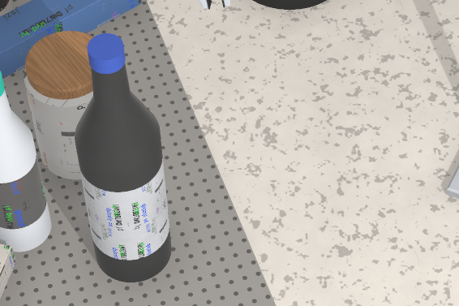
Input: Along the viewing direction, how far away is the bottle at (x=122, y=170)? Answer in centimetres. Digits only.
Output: 117.5
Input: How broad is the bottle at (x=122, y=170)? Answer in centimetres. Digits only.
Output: 7.4
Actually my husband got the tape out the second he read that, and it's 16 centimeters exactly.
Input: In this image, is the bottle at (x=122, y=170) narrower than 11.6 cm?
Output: no
